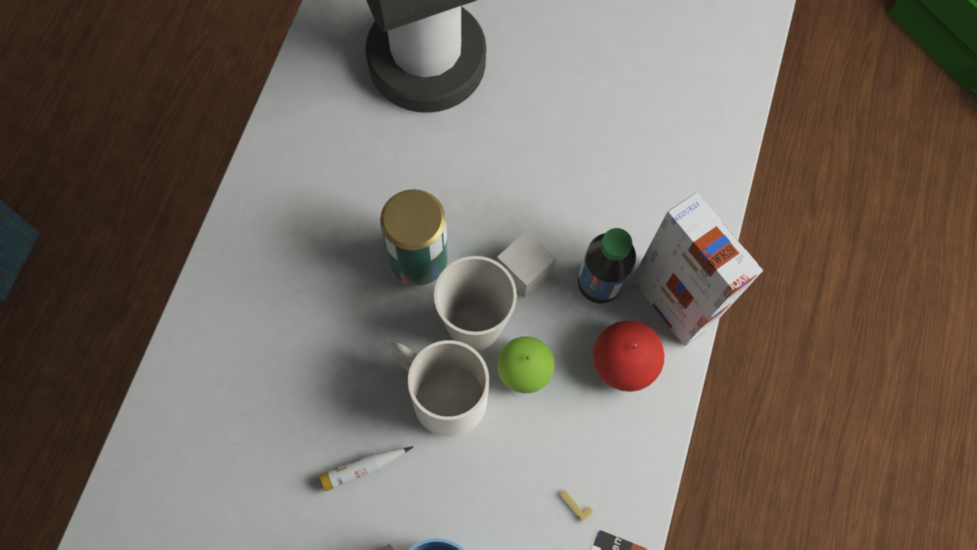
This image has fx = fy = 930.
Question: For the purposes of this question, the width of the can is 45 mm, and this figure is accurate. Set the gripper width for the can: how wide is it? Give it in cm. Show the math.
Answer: Real size ≈ 4.5 cm (as stated)
So the width is 4.5 cm.
